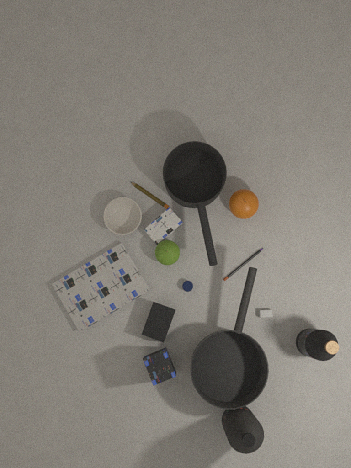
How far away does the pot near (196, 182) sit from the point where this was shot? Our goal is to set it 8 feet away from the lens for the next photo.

6.8 feet

